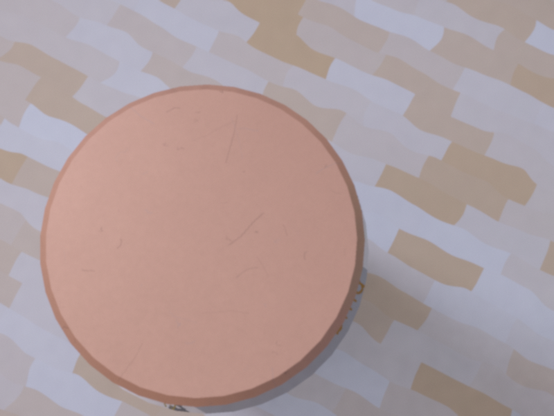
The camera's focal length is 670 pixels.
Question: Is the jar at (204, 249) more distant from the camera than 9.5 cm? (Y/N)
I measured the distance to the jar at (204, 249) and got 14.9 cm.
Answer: Y.

